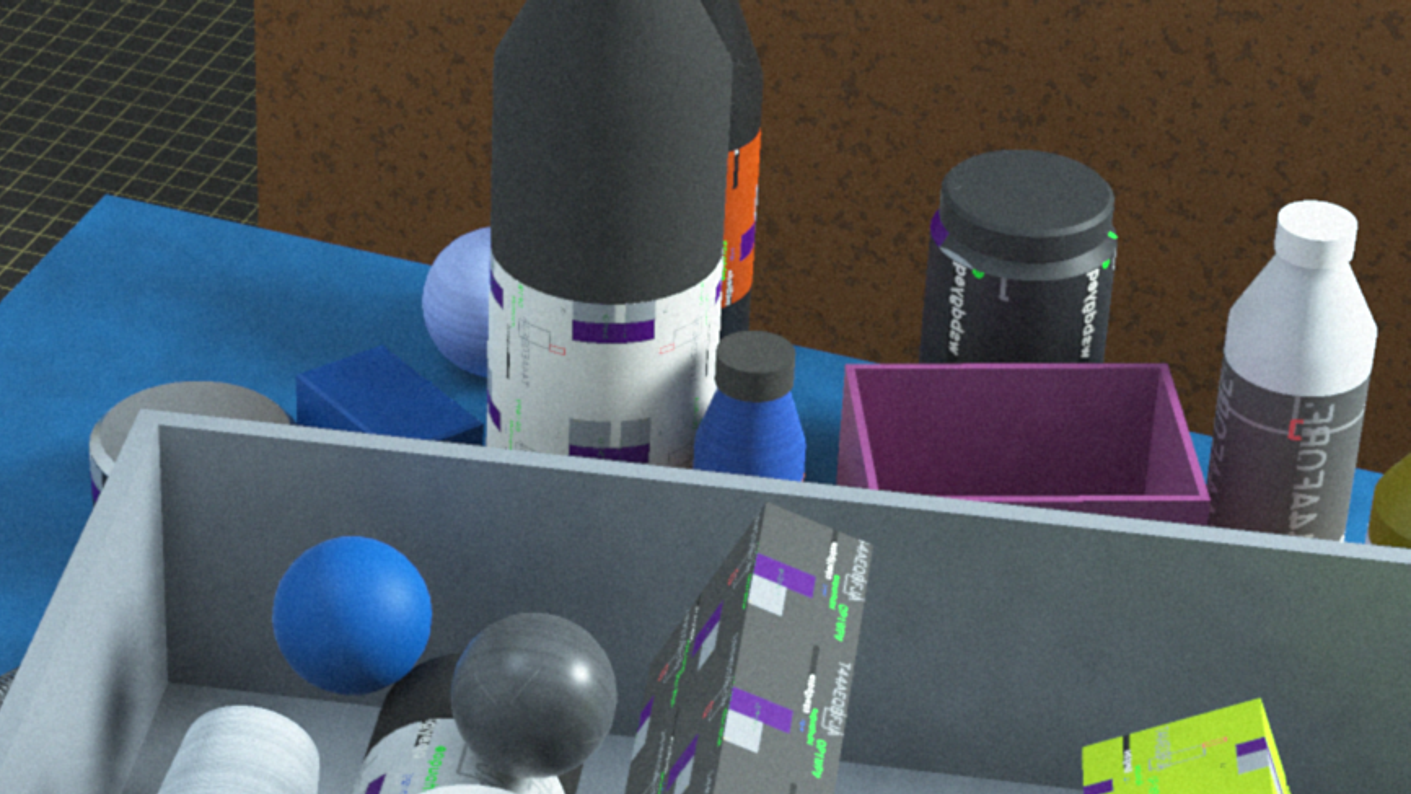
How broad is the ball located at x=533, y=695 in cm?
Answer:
Looks like 6 cm.
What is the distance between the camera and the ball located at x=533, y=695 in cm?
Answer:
I'd say 138 cm.
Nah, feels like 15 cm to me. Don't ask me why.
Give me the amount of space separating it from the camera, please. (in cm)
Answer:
Maybe 138 cm.
